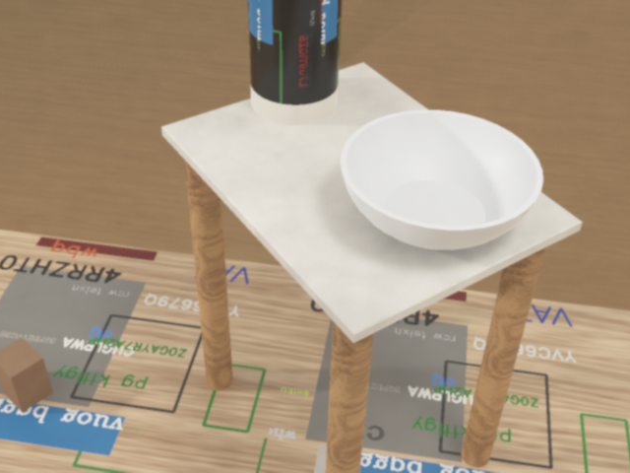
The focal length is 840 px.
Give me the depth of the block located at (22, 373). 25.5 inches.
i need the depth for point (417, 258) Roughly 17.9 inches from the viewpoint.
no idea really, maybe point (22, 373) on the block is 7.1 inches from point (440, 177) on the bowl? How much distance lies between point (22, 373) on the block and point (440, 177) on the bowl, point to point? I'd say 14.2 inches.
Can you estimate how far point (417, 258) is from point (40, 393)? That's roughly 14.5 inches.
